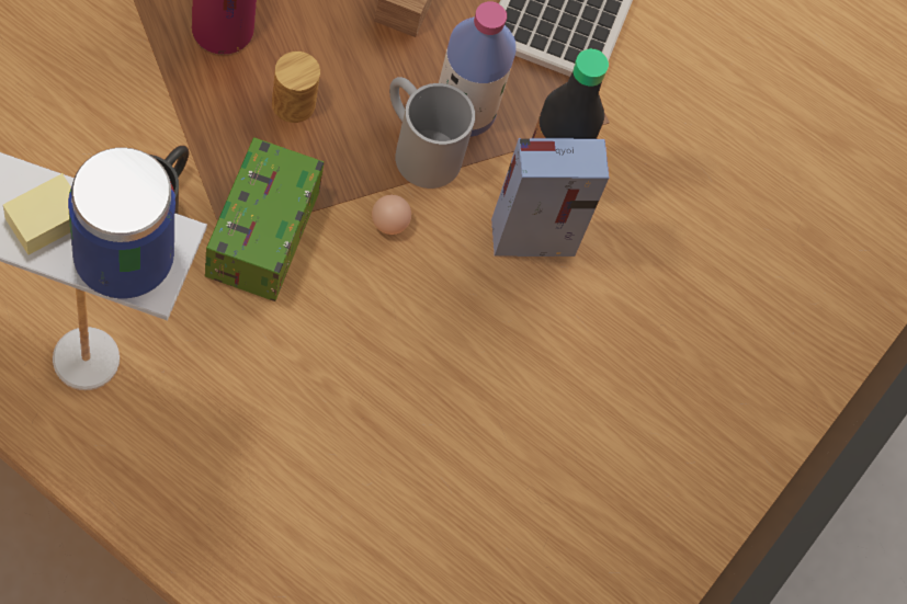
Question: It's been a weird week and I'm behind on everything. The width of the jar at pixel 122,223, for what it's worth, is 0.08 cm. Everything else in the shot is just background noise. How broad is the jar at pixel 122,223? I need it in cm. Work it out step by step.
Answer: 0.08 cm can't be right, so I'll go by the picture.
Depth ≈ 153.8 cm
Edge pixels: (69, 223), (174, 223)
Size in the image = 174 − 69 = 105 px
Focal length ≈ 1970 px
Physical size = depth × size in the image / focal length = 153.8 × 105 / 1970 = 8.2 cm
